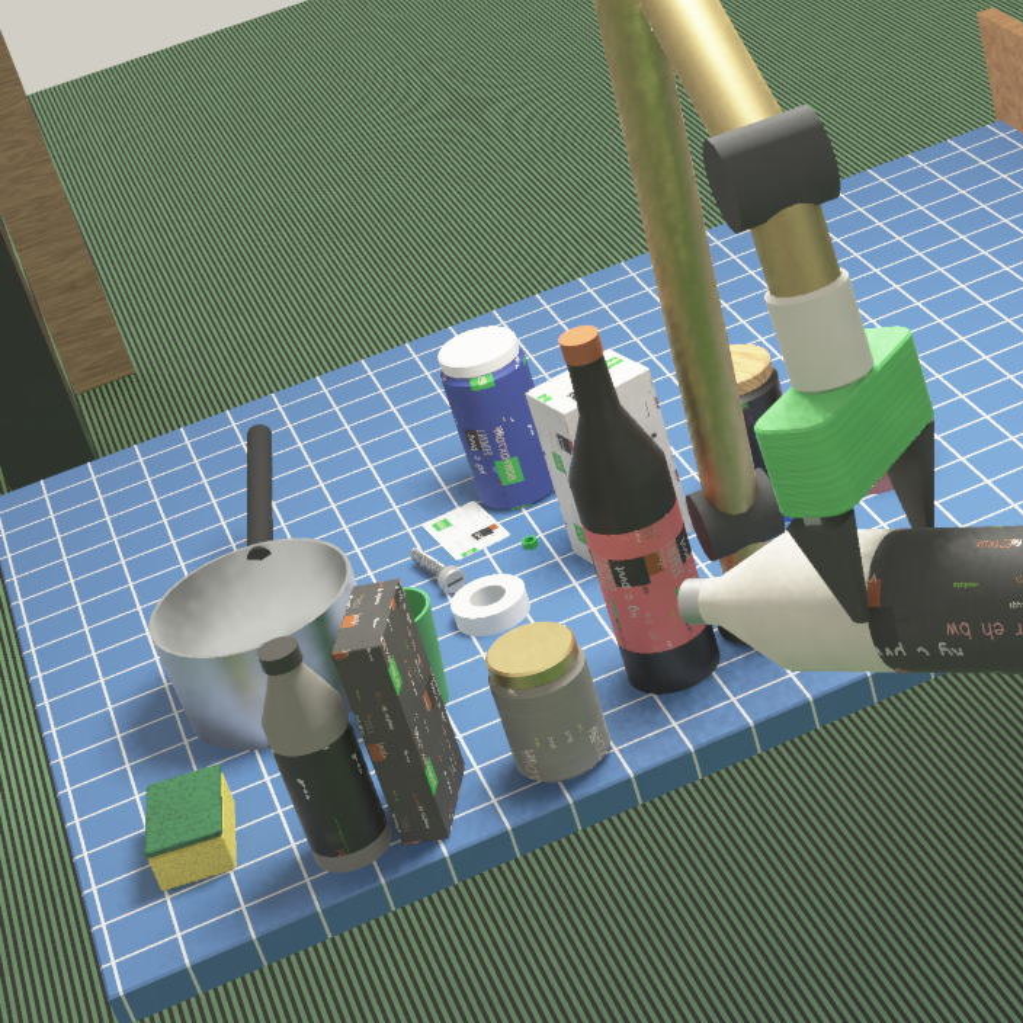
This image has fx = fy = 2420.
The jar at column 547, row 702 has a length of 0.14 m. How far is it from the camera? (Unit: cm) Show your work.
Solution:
True size ≈ 14.0 cm (from the question)
Edge pixels: (521, 625), (572, 778)
Size in pixels = √((572 − 521)² + (778 − 625)²) = 161 px
Depth = focal length × true size / size in pixels = 2420 × 14.0 / 161 = 210.4 cm
